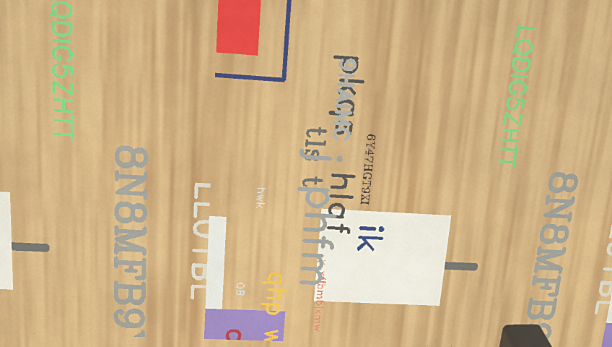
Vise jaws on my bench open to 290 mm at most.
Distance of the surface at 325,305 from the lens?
204 mm

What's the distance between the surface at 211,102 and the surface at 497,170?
103 mm

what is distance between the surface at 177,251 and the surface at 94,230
29 mm

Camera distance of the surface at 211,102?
186 mm

